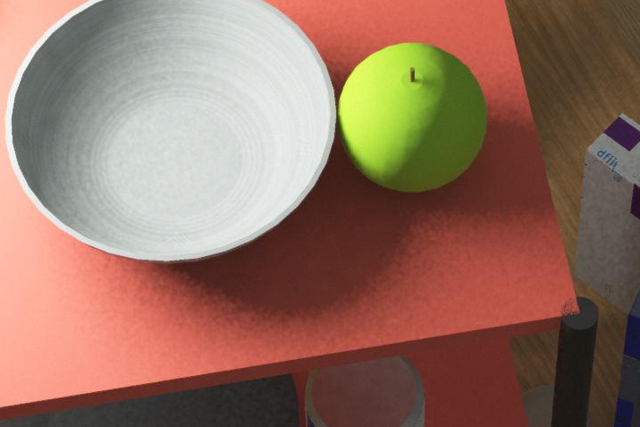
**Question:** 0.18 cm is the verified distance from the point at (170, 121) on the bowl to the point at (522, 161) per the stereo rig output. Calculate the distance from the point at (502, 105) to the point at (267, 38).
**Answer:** roughly 0.13 m

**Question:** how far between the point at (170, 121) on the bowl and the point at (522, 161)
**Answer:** 0.18 cm can't be right. It looks like about 0.18 m.

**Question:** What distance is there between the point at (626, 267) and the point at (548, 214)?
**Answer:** approx 0.59 m

